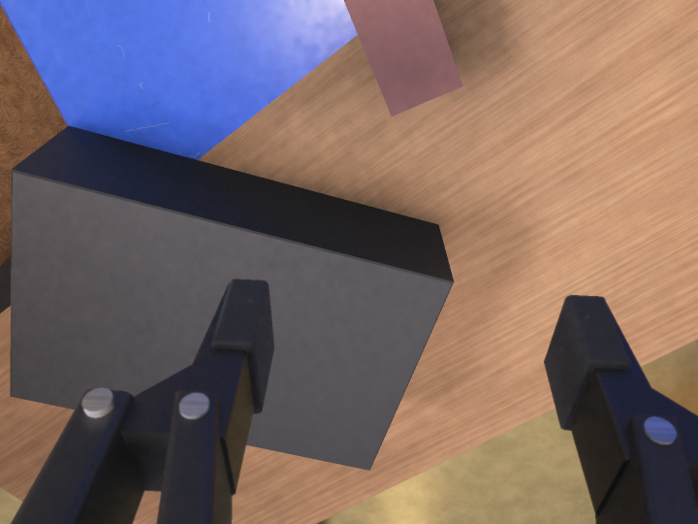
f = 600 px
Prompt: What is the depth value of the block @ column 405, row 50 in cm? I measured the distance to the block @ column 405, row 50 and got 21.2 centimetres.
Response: 21.2 centimetres

